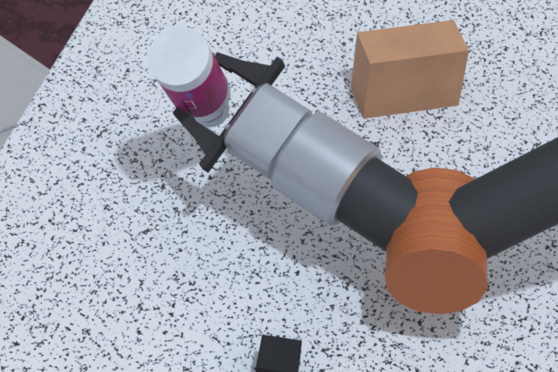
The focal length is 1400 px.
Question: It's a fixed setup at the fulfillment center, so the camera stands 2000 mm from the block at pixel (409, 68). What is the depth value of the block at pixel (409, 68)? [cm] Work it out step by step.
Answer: Distance = 200.0 cm (your figure)
No estimate is needed, so the answer is 200.0 cm.
